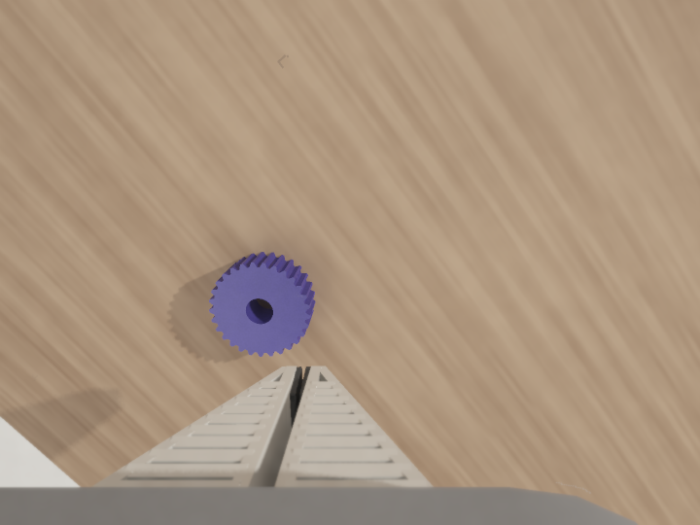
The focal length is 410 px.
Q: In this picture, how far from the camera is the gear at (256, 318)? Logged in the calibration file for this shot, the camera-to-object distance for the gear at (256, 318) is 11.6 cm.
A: 11.6 cm.
